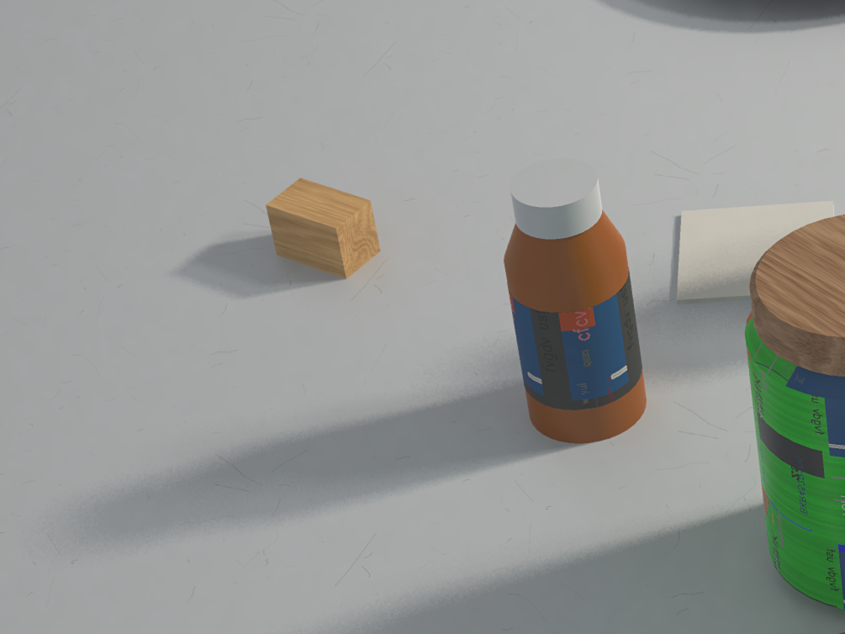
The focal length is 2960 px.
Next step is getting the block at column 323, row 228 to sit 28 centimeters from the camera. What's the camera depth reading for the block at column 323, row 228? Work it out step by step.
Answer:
Real size ≈ 4.6 cm
Edges: (267, 209), (379, 246)
Size in pixels = sqrt((379 - 267)^2 + (246 - 209)^2) = 118 px
Distance = focal length * real size / size in pixels = 2960 * 4.6 / 118 = 115.4 cm
